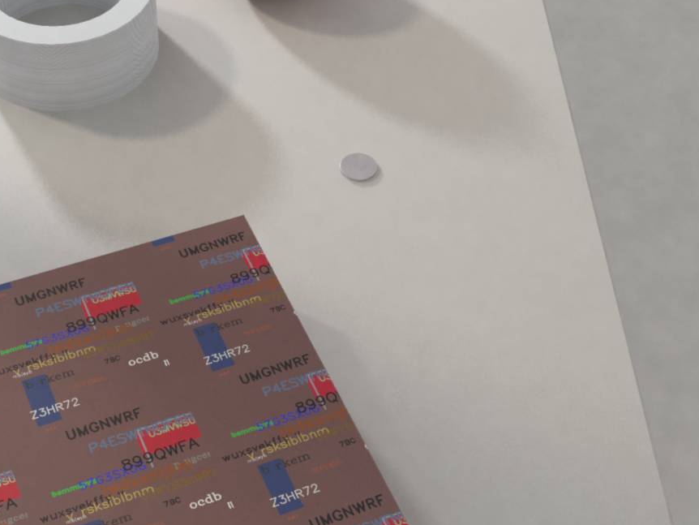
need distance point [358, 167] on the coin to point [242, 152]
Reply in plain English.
It's about 6.3 cm.
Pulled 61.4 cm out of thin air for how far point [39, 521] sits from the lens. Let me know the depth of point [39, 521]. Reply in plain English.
That's 59.3 cm.
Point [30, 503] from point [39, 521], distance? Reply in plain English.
That's roughly 0.9 cm.
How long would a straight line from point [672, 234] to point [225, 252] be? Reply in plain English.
About 131 cm.
